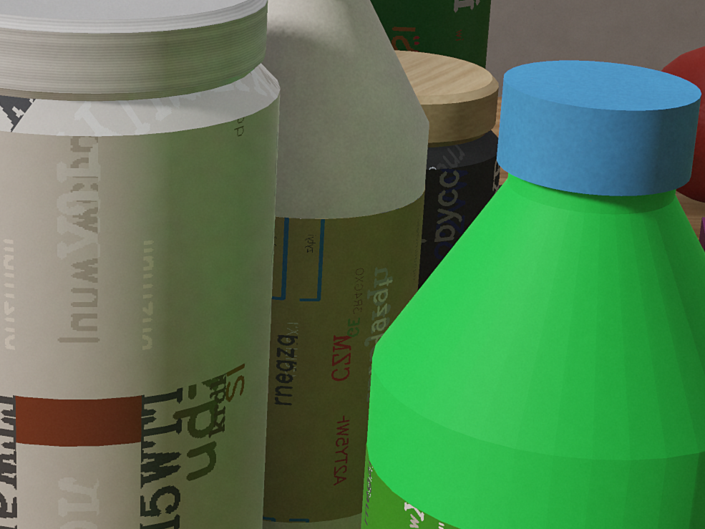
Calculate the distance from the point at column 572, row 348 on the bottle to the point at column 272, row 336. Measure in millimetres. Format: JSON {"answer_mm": 159}
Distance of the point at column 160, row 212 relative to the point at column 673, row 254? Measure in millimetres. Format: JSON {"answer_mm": 102}
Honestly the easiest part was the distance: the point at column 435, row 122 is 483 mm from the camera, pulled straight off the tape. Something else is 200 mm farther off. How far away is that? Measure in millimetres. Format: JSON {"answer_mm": 683}
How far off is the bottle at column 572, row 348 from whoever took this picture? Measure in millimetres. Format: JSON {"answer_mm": 256}
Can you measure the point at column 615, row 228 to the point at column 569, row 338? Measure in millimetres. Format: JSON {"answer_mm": 18}
